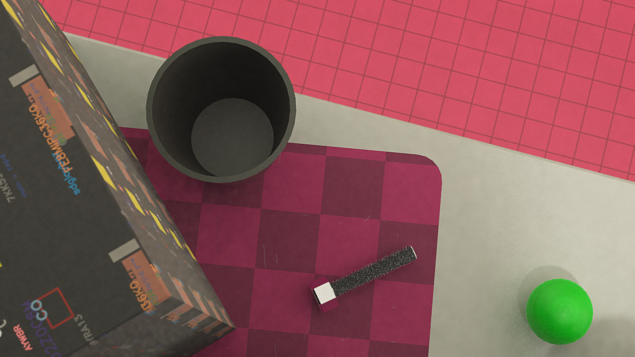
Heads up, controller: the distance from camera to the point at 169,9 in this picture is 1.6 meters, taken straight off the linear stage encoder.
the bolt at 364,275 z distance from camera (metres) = 0.63
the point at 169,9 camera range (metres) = 1.6
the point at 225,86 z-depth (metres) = 0.637
